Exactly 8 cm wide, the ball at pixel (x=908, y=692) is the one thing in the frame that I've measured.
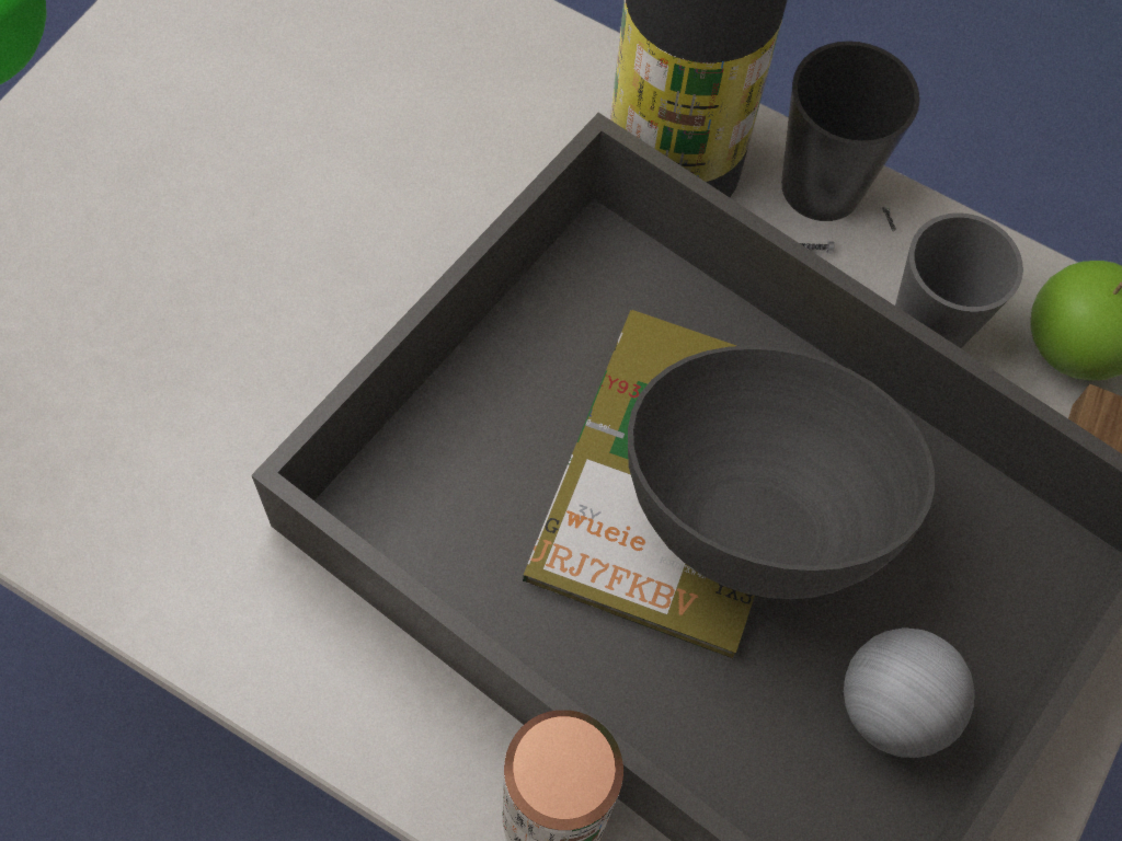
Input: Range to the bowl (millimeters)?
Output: It's 1019 mm away.
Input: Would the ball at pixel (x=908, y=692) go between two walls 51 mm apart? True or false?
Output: false
